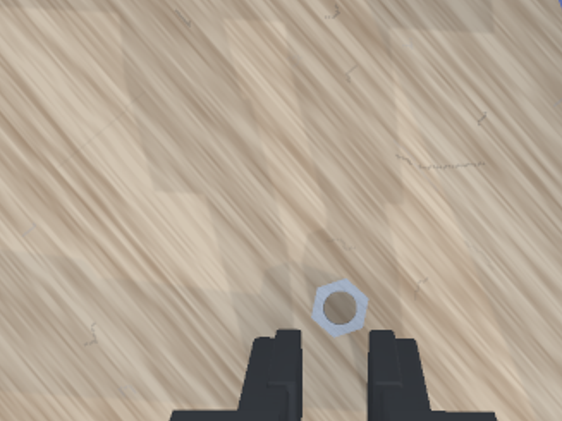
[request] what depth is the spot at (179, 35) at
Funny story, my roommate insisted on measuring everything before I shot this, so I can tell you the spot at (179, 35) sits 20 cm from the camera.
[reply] 20 cm.
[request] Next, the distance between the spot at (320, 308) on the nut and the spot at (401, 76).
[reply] Approx. 6 cm.
